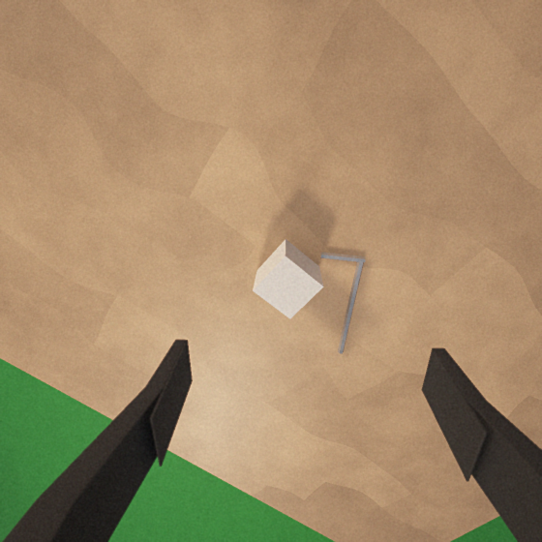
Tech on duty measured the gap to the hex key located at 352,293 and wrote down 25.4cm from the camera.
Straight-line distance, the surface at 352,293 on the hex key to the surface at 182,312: 13.6cm.
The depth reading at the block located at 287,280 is 22cm.
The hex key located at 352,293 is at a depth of 25.4cm.
